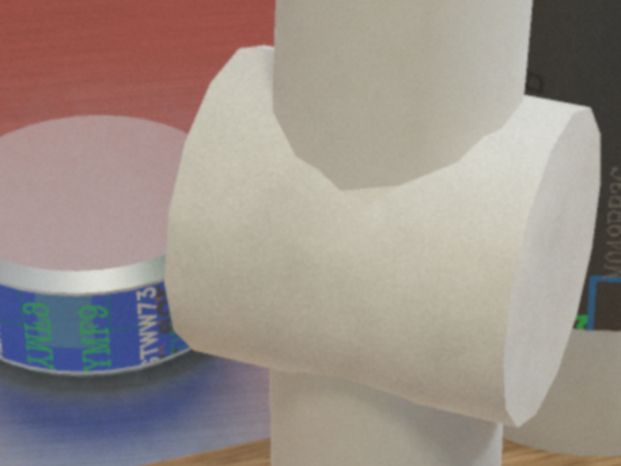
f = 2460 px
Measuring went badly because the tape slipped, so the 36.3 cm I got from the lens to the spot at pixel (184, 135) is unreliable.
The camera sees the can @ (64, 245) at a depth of 65.1 cm.
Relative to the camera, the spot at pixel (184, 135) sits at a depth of 69.5 cm.
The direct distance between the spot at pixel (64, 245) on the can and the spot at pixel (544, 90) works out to 14.7 cm.
